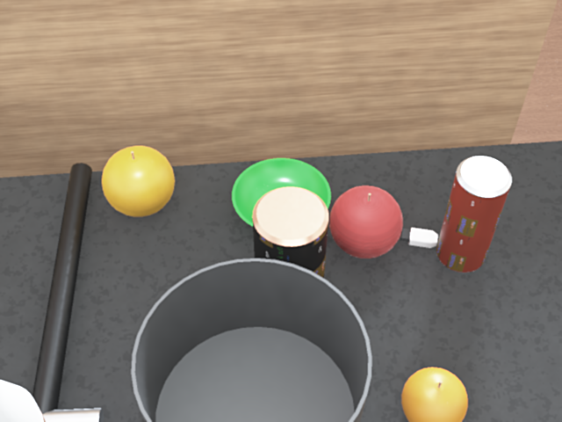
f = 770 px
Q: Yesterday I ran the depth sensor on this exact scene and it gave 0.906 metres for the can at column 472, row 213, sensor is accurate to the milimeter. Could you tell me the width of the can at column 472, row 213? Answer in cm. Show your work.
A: Depth ≈ 90.6 cm, as given
Endpoints: (446, 208), (497, 221)
Apparent size = √((497 − 446)² + (221 − 208)²) = 53 px
Real size = depth × apparent size / focal length = 90.6 × 53 / 770 = 6.2 cm
